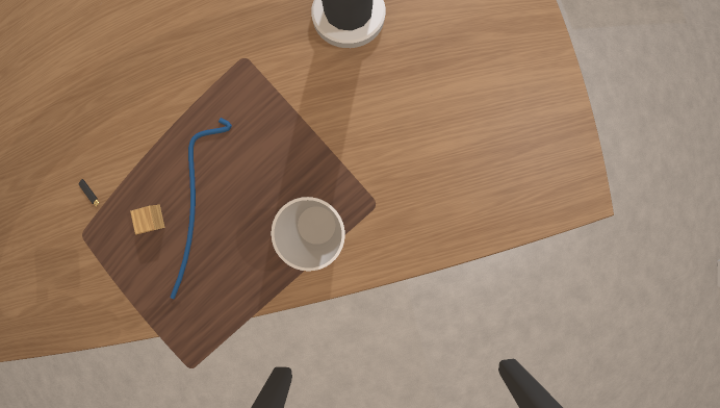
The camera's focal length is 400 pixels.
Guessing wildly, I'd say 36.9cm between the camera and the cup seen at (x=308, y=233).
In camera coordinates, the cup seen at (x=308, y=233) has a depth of 46.7cm.
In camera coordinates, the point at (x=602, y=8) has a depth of 118.5cm.
